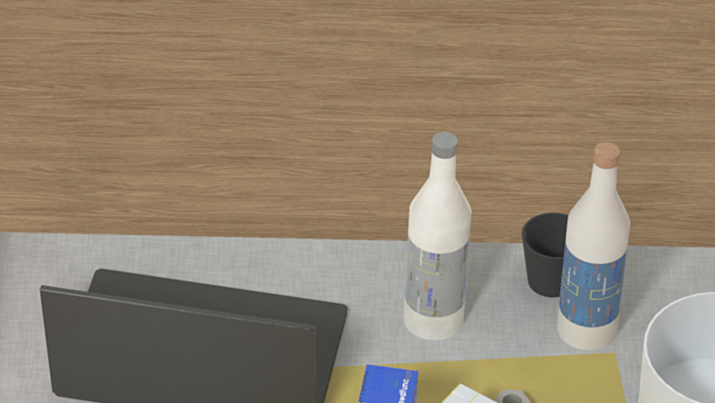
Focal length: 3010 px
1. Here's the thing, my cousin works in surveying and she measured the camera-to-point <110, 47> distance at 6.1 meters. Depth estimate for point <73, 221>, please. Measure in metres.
5.72 meters.
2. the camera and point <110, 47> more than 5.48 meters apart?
Yes.
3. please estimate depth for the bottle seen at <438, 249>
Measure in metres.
4.36 meters.
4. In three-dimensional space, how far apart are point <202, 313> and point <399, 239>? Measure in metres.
1.58 meters.
